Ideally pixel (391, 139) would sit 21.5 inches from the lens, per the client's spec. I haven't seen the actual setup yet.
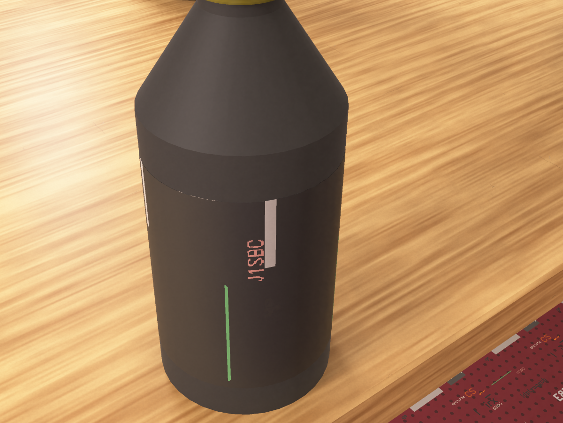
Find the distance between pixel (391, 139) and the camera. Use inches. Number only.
17.9
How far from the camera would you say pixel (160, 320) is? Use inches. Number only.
11.4
